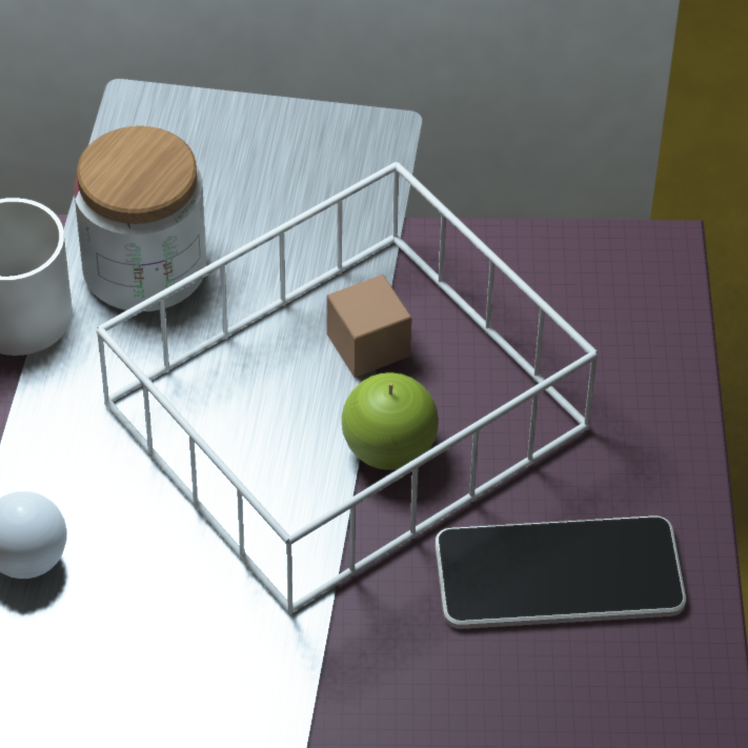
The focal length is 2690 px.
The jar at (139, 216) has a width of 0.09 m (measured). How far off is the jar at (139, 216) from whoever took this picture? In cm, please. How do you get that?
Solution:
True span ≈ 9.0 cm (your figure)
Edge pixels: (77, 223), (203, 210)
Span in pixels = √((203 - 77)² + (223 - 210)²) = 127 px
Distance from the camera = focal length × true span / span in pixels = 2690 × 9.0 / 127 = 190.6 cm
